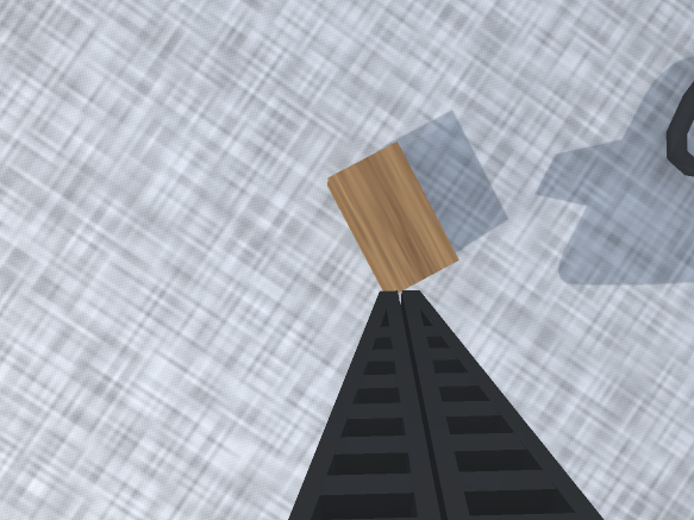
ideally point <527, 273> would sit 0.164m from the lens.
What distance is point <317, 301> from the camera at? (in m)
~0.189m
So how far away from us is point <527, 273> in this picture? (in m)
~0.193m
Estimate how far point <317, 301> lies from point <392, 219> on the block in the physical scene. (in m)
~0.041m
